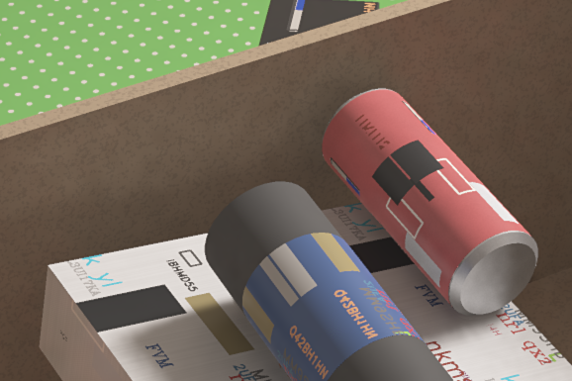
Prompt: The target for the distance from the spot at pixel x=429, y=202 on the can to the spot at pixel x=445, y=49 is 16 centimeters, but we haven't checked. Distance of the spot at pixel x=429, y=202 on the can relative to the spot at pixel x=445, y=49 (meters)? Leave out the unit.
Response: 0.14

